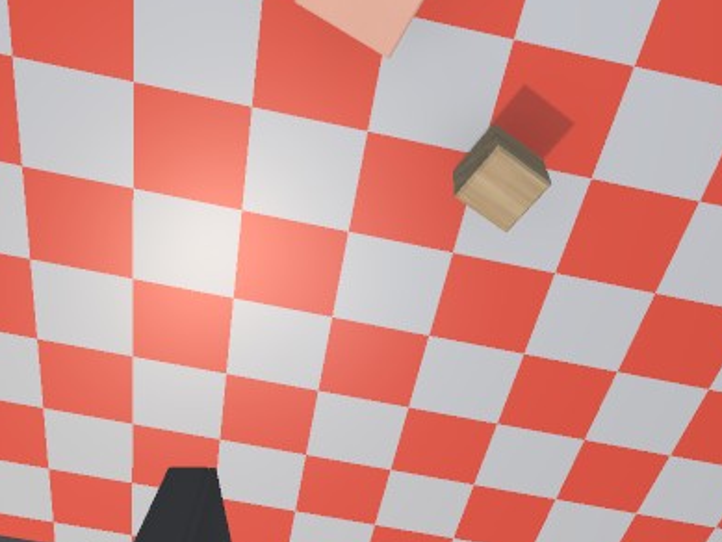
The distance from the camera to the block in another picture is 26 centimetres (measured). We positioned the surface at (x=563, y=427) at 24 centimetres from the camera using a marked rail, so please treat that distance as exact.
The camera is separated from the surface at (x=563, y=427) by 24 centimetres.
